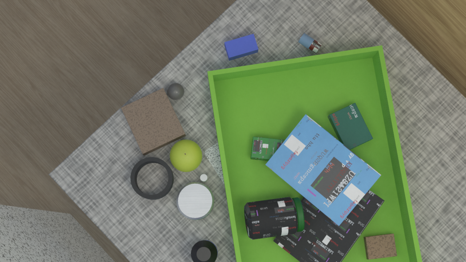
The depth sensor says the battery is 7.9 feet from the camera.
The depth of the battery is 7.9 feet.
